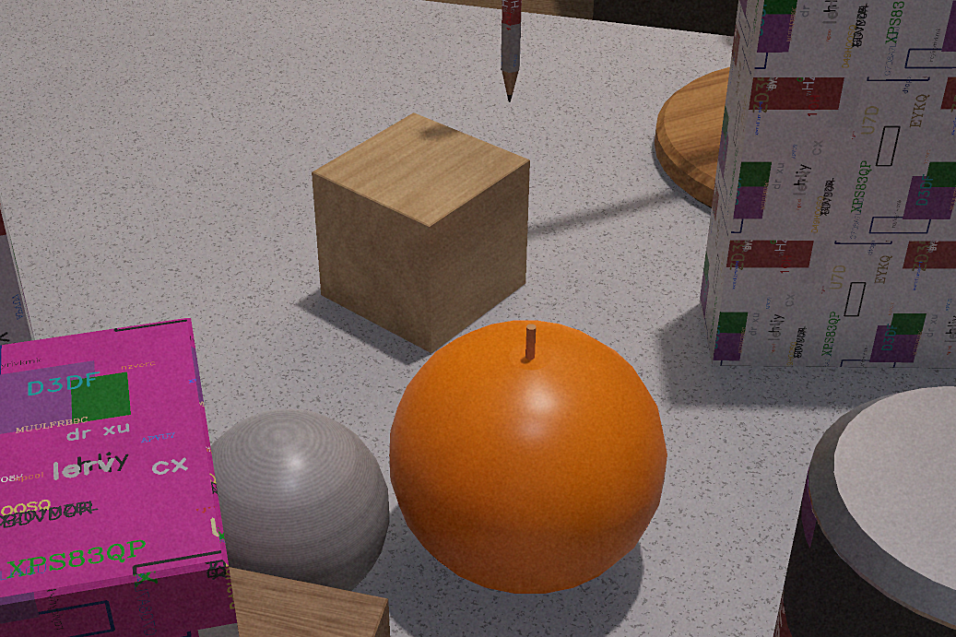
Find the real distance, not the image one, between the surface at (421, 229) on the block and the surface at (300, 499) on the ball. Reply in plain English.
Taking depth into account, the surface at (421, 229) on the block and the surface at (300, 499) on the ball are 5 in apart.

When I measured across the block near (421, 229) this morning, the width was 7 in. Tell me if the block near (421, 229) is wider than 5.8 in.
yes

